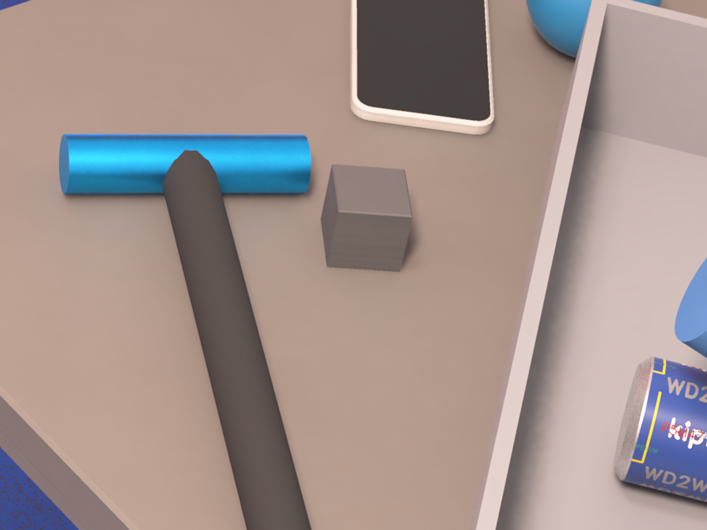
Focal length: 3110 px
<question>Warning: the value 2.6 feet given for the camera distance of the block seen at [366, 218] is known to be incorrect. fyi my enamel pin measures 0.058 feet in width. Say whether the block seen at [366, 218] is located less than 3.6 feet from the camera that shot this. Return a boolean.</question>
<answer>False</answer>
